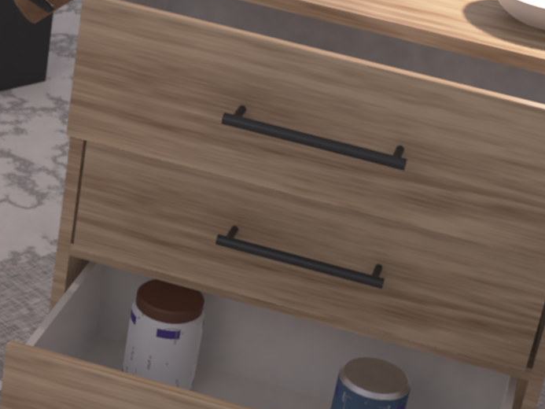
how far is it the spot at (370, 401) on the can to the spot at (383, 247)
Approximately 0.16 meters.
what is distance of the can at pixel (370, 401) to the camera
Looks like 1.56 meters.
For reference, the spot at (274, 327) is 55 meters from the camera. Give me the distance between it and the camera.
It looks closer to 1.72 meters, so I'd double-check that 55 meters.
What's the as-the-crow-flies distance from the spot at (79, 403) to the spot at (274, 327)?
Approximately 0.3 meters.
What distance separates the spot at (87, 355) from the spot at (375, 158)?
Around 0.5 meters, point to point.
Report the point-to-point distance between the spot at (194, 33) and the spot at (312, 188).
Roughly 0.18 meters.
